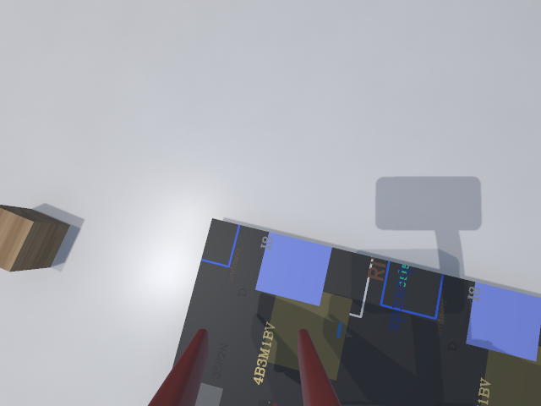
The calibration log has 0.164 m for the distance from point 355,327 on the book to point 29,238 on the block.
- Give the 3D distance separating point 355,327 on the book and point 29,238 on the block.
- 0.164 m
